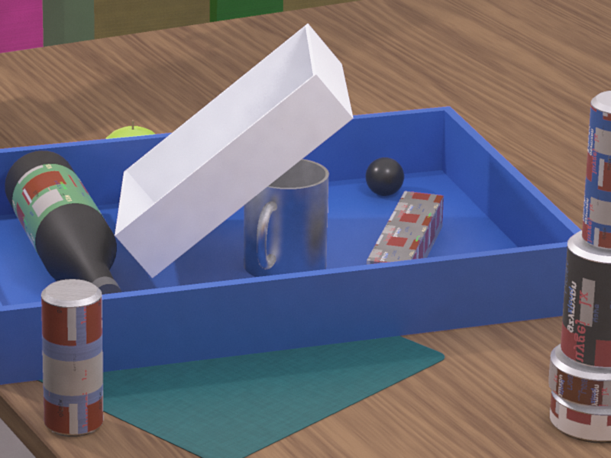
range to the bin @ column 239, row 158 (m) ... 2.4
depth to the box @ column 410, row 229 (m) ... 2.6
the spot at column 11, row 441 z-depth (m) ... 4
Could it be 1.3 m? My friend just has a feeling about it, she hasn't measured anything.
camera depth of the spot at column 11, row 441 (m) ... 4
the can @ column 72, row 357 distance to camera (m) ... 2.2
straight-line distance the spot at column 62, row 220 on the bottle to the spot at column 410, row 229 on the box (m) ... 0.4
